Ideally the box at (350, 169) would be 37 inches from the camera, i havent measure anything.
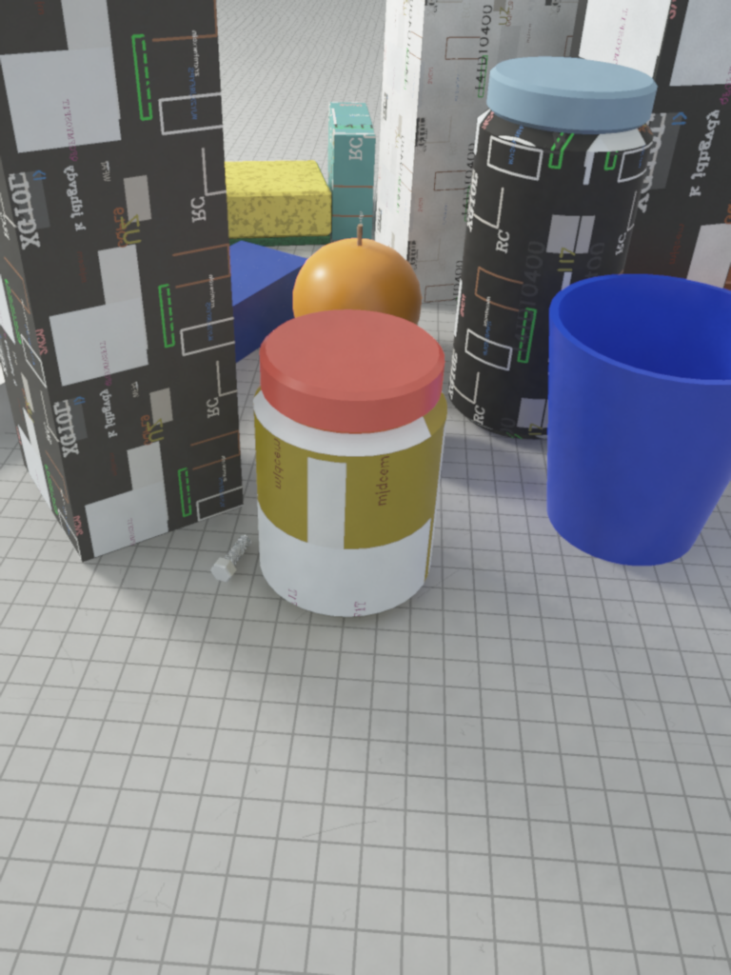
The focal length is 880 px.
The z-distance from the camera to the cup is 11.8 inches.
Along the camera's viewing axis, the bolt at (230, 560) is 13 inches out.
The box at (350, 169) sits 22.8 inches from the camera.
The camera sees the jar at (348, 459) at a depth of 10.6 inches.
